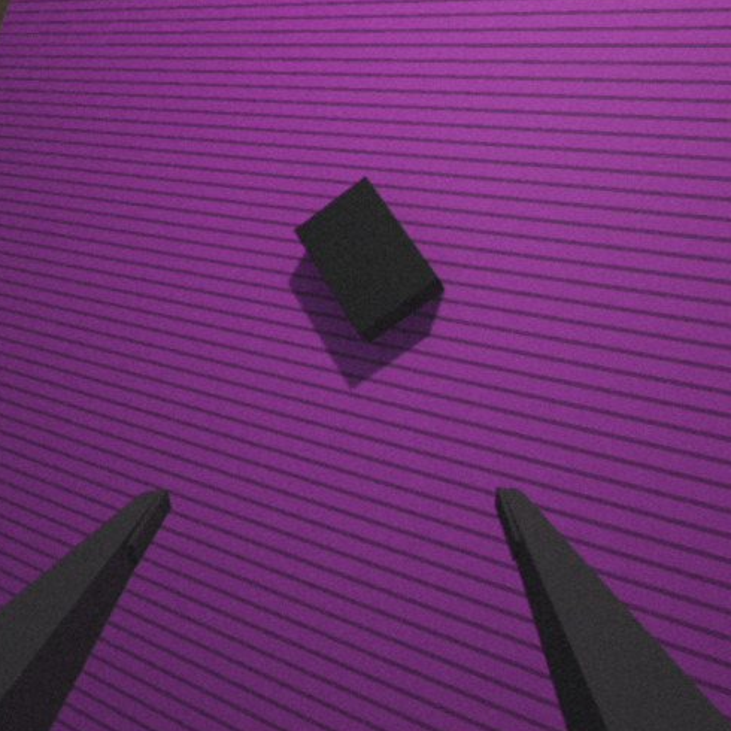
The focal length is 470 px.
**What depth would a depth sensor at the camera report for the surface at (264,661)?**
about 326 mm

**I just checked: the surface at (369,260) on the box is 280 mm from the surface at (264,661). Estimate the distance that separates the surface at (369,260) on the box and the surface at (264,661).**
280 mm

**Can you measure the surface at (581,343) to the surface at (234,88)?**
about 357 mm

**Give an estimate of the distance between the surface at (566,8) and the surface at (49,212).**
about 474 mm

